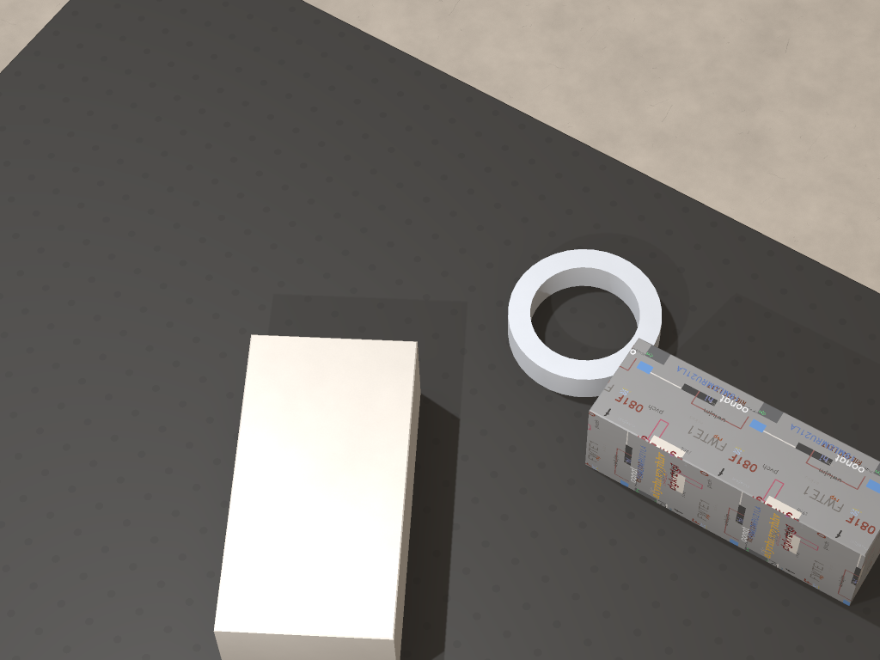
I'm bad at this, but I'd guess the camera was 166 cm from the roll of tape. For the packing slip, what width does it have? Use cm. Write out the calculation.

Depth ≈ 151.9 cm
Endpoints: (521, 367), (638, 270)
Size in the image = sqrt((638 - 521)^2 + (367 - 270)^2) = 152 px
Focal length ≈ 2190 px
Physical size = depth * size in the image / focal length = 151.9 * 152 / 2190 = 10.5 cm
